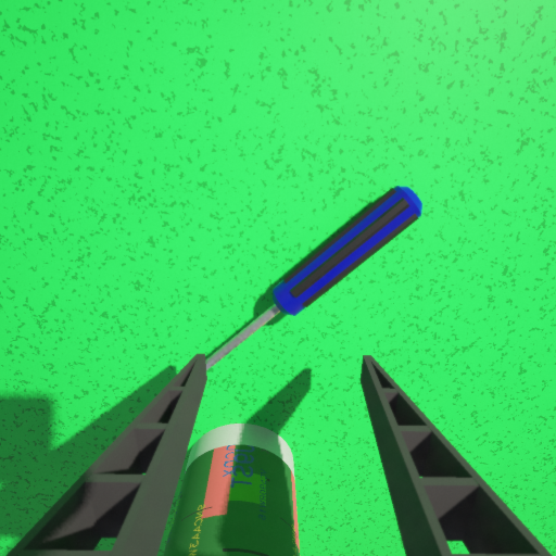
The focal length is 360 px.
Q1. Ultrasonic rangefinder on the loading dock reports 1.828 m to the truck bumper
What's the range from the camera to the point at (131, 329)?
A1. 0.177 m.

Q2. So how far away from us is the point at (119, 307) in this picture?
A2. 0.173 m.

